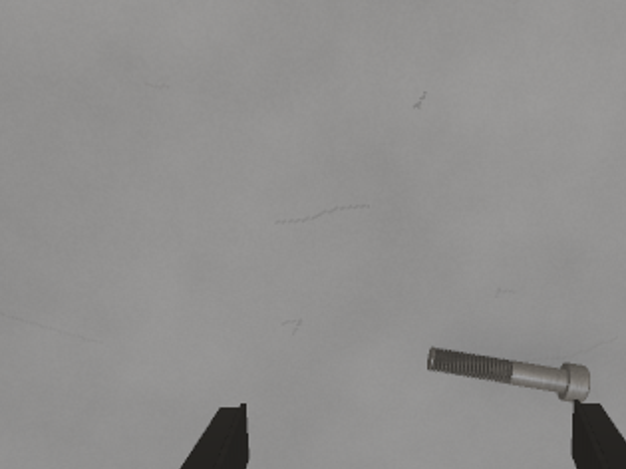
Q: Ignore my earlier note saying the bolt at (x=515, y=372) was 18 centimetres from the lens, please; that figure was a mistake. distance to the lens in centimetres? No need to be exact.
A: 19
